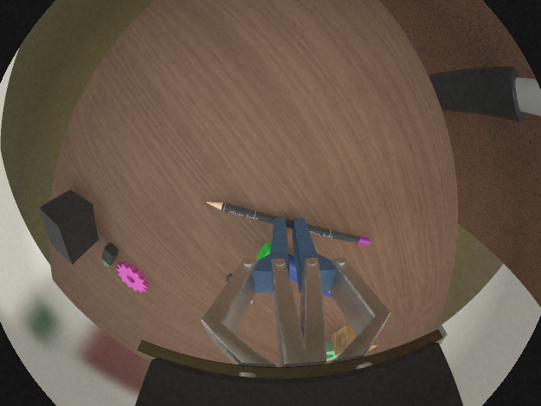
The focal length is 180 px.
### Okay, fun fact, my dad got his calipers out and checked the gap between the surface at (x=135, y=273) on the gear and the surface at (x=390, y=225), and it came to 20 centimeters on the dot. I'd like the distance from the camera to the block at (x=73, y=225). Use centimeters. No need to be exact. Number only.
8

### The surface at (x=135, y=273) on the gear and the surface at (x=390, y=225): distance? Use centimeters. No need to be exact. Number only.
20

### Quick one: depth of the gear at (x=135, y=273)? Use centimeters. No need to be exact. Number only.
12

